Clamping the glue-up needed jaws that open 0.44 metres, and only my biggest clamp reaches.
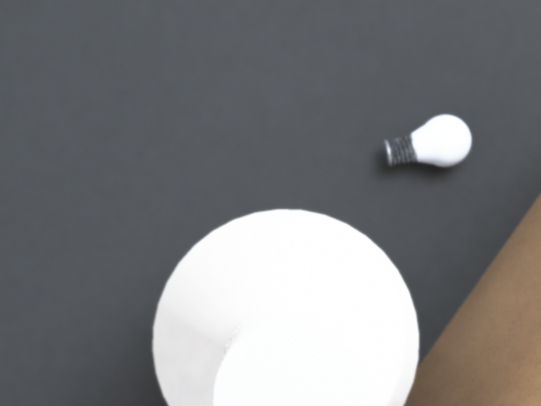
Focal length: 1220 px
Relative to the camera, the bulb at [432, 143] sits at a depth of 0.51 metres.
